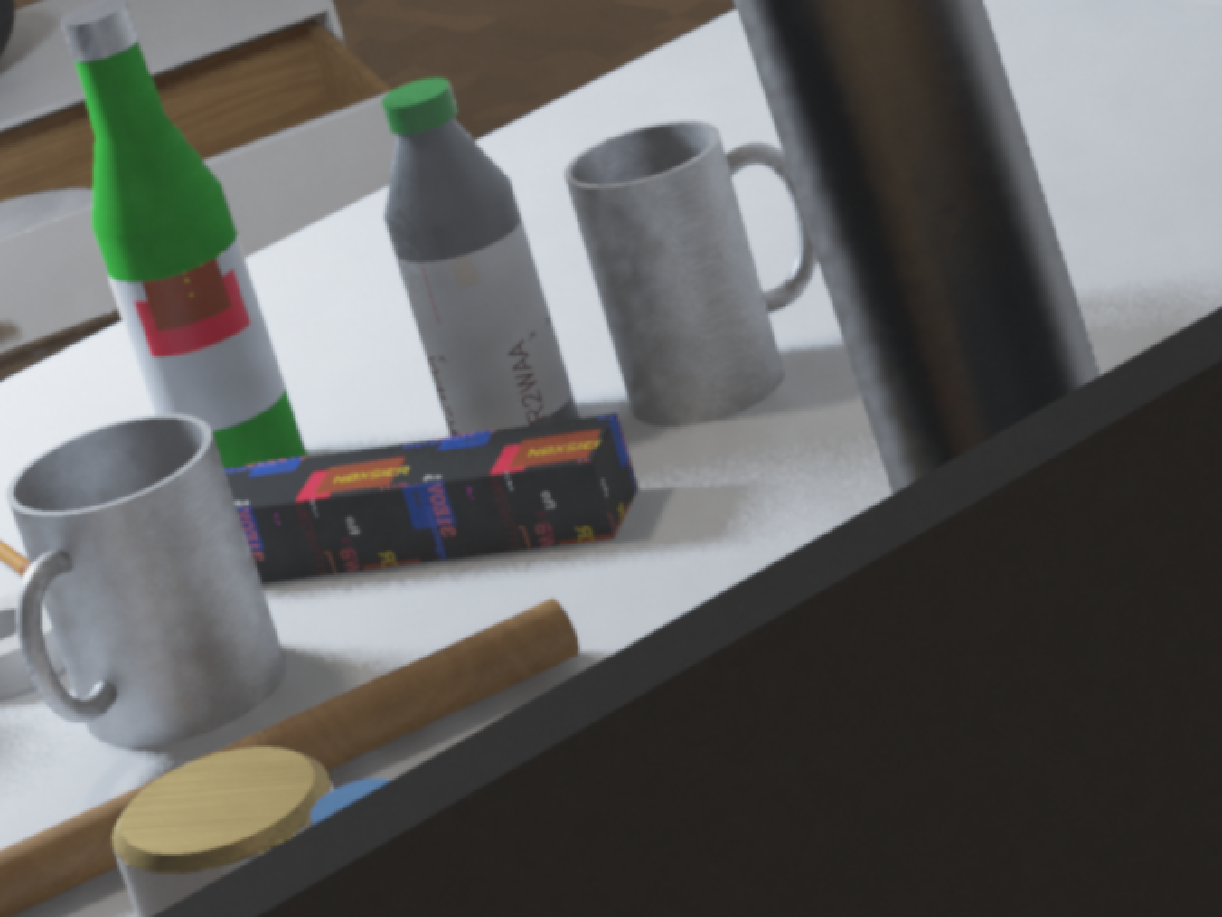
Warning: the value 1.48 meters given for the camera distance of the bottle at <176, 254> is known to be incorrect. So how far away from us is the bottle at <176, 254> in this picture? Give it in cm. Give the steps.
Real span ≈ 5.9 cm
Edges: (103, 261), (232, 218)
Span in the image = √((232 - 103)² + (261 - 218)²) = 136 px
Focal length ≈ 4170 px
Depth = focal length × real span / span in the image = 4170 × 5.9 / 136 = 180.9 cm
